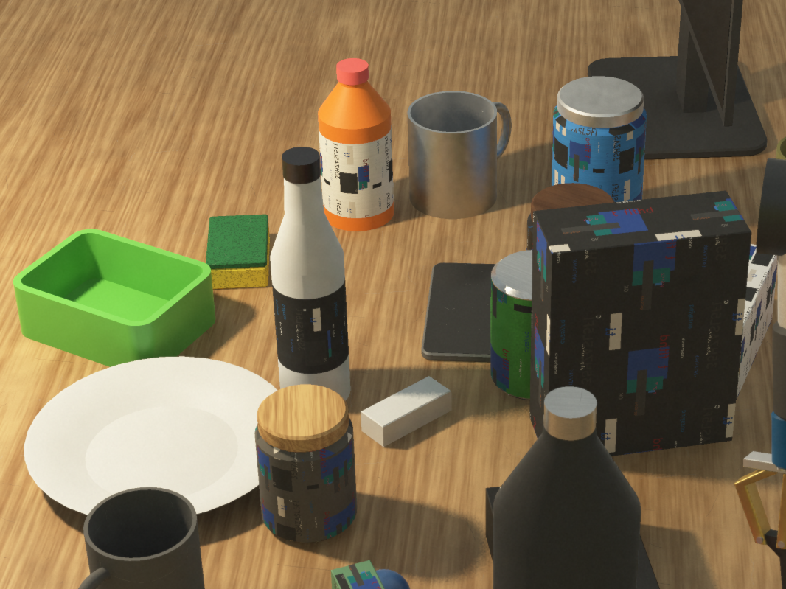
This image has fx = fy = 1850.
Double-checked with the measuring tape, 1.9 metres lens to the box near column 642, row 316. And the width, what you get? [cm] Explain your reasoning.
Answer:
Distance ≈ 190.0 cm (your figure)
Endpoints: (532, 321), (742, 324)
Size in the image = sqrt((742 - 532)^2 + (324 - 321)^2) = 210 px
Physical size = distance * size in the image / focal length = 190.0 * 210 / 1850 = 21.6 cm
